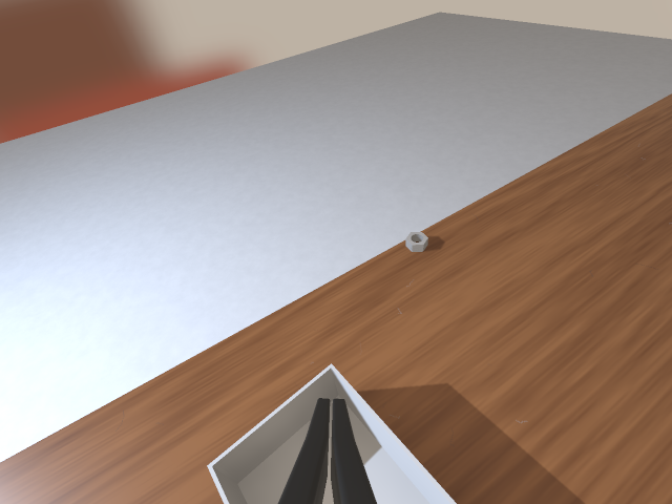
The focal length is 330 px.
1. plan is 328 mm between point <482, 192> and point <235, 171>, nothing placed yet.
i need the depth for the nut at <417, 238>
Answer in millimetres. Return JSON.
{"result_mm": 348}
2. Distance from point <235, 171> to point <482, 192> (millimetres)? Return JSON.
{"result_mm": 1619}
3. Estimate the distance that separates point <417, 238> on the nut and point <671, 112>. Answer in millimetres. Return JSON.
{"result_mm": 445}
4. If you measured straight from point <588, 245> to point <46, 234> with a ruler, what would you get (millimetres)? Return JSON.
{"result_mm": 2705}
